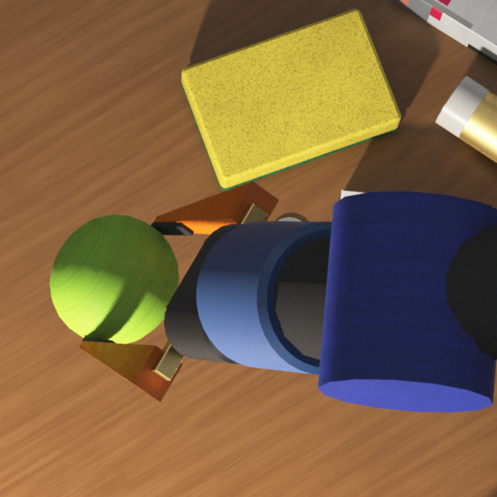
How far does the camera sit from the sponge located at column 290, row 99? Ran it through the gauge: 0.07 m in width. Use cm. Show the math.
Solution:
Physical size = 7.0 cm (your figure)
Opposite edges: (269, 38), (312, 160)
Size in pixels = sqrt((312 - 269)**2 + (160 - 38)**2) = 129 px
Focal length ~ 2910 px
Distance from the camera = focal length * physical size / size in pixels = 2910 * 7.0 / 129 = 157.9 cm
